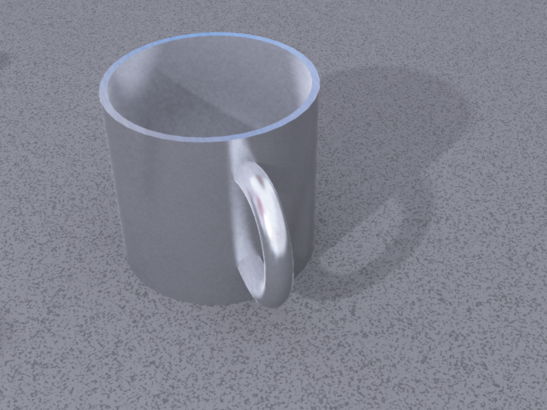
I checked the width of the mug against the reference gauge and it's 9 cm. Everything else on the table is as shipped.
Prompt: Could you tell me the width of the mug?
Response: 9 cm

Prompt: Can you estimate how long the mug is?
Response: 13 cm

